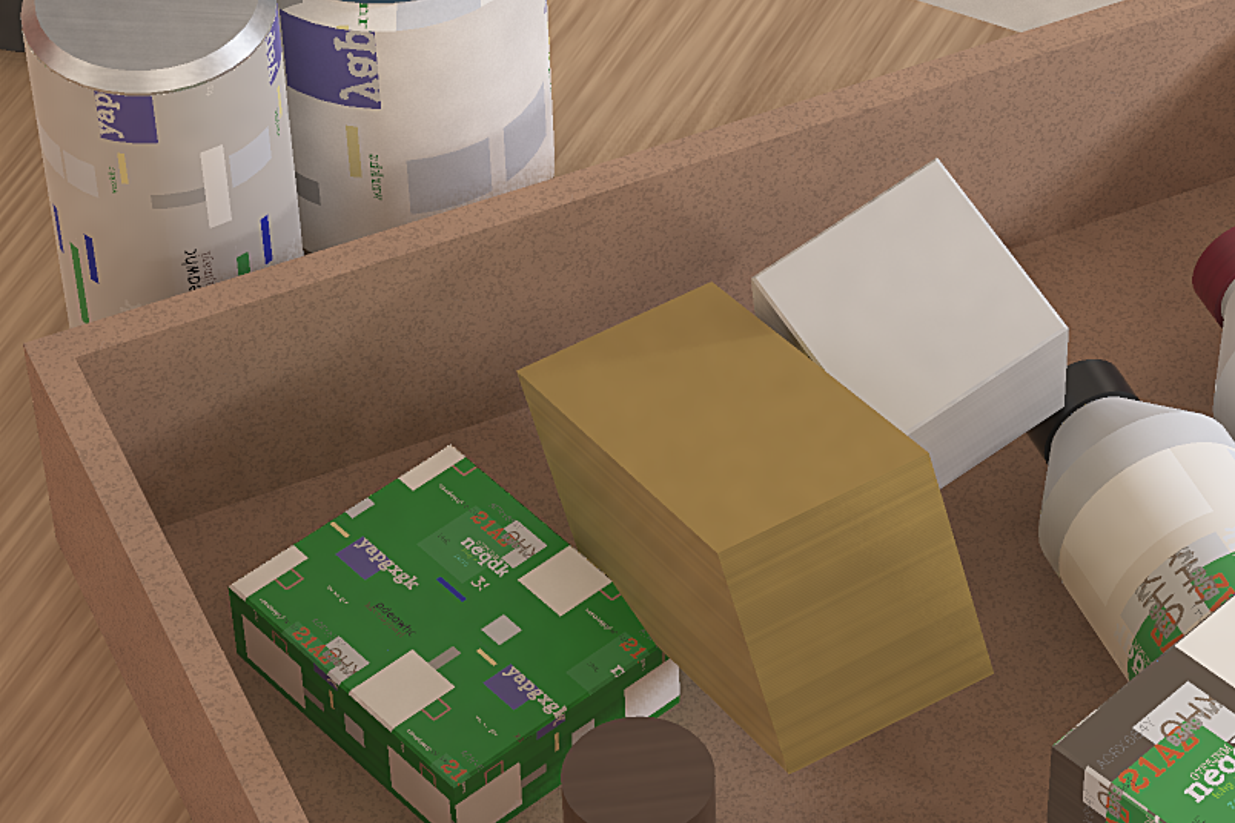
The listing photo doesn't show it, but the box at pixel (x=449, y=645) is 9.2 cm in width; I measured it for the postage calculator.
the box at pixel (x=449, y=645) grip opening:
9.2 cm
